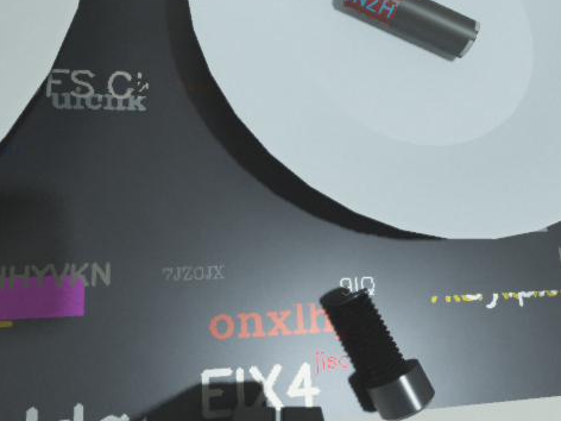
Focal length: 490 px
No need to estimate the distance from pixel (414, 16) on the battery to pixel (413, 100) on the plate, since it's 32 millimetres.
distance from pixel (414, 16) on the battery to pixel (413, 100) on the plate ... 32 millimetres.
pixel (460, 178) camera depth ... 181 millimetres.
